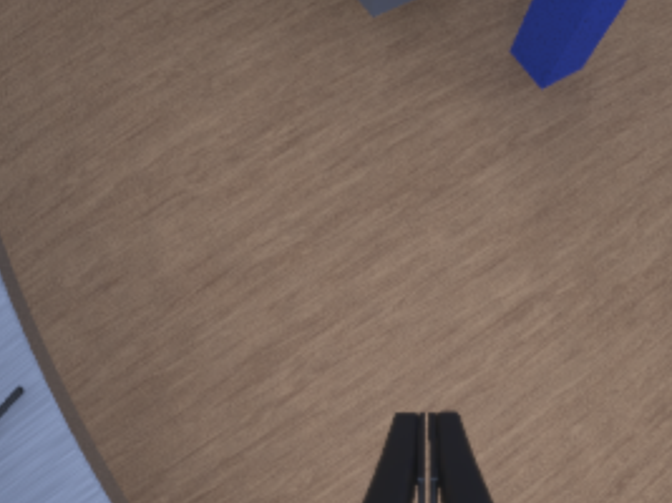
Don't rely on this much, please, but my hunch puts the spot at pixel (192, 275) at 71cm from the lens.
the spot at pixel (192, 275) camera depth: 132.2cm
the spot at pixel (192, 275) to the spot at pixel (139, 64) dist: 64.6cm
